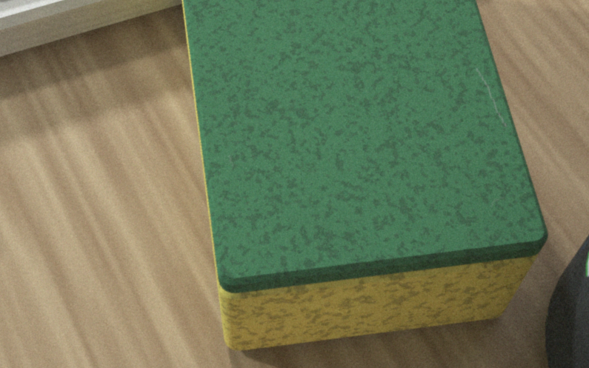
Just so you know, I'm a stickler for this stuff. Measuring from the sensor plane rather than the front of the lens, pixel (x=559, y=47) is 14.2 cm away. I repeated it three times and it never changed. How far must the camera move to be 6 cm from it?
8.2 cm
